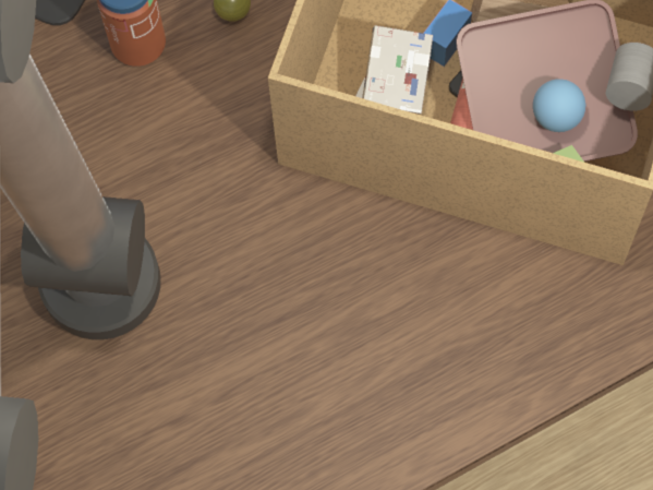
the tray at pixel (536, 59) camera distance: 191 centimeters.
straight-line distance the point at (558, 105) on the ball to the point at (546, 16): 12 centimeters.
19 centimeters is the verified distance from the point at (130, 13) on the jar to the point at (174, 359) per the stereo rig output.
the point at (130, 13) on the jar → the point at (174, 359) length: 19 centimeters.
